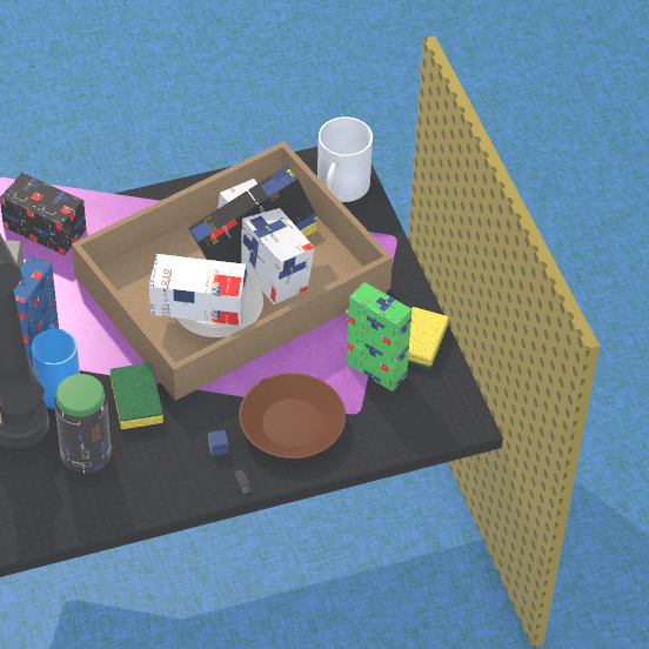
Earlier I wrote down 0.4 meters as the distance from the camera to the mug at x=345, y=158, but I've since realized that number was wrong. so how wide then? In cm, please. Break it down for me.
Distance from the camera ~ 357.7 cm
Endpoints: (317, 157), (371, 160)
Apparent size = sqrt((371 - 317)**2 + (160 - 157)**2) = 54 px
Focal length ~ 2230 px
Actual size = distance from the camera * apparent size / focal length = 357.7 * 54 / 2230 = 8.7 cm
